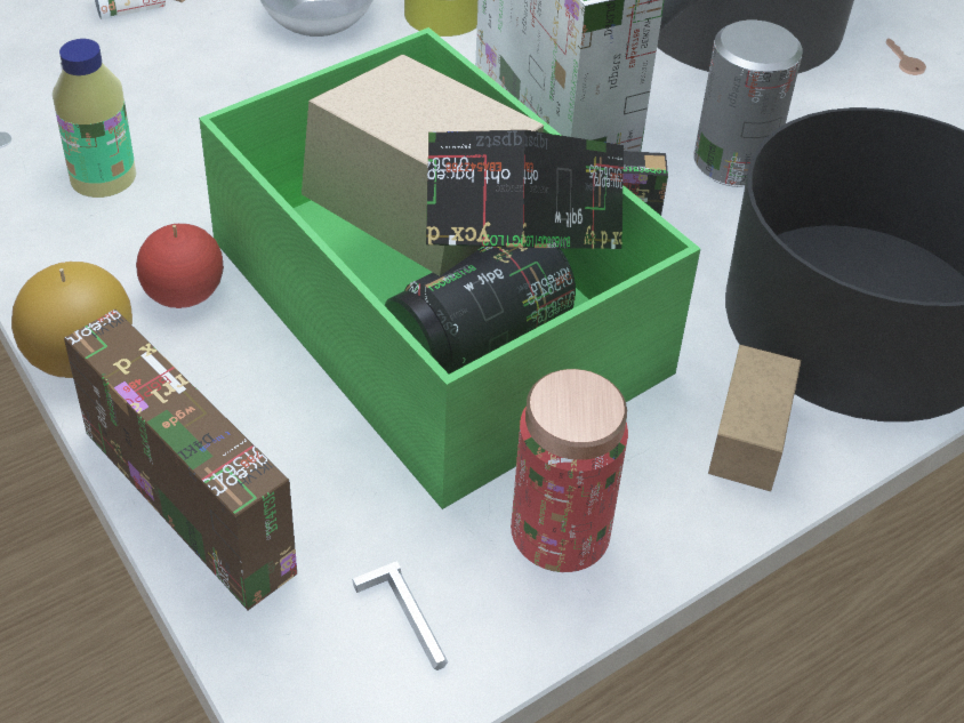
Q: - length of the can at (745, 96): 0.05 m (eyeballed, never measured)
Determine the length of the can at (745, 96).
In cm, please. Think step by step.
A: Distance ≈ 107.0 cm
Opposite edges: (725, 184), (764, 21)
Span in pixels = √((764 − 725)² + (184 − 21)²) = 168 px
Focal length ≈ 1360 px
Real span = distance × span in pixels ÷ focal length = 107.0 × 168 ÷ 1360 = 13.2 cm
